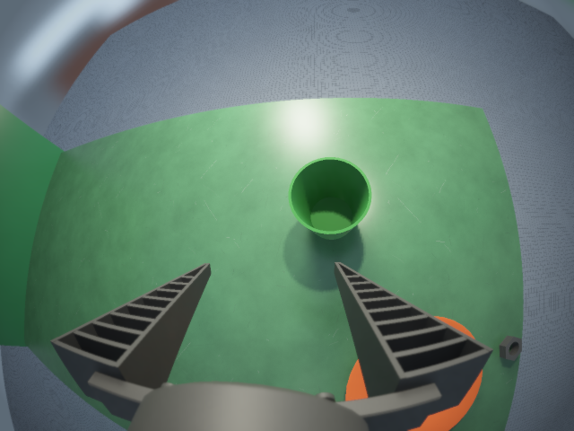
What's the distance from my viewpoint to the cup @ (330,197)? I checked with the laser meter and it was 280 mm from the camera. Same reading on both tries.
280 mm
